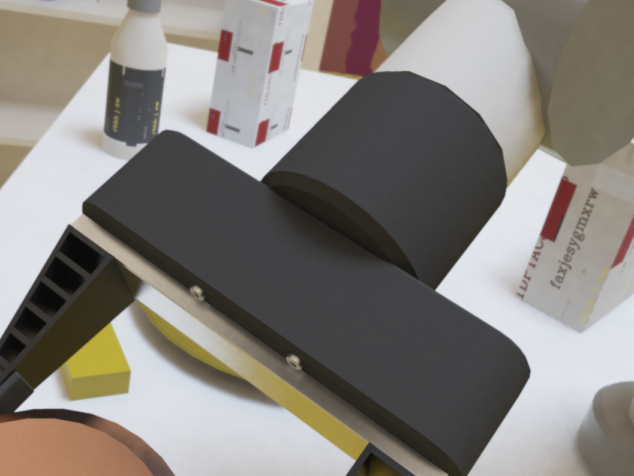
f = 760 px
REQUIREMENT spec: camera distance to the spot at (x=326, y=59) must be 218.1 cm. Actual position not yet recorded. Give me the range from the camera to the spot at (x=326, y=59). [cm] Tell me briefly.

About 381.7 cm.

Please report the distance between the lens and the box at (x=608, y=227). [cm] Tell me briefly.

58.6 cm, roughly.

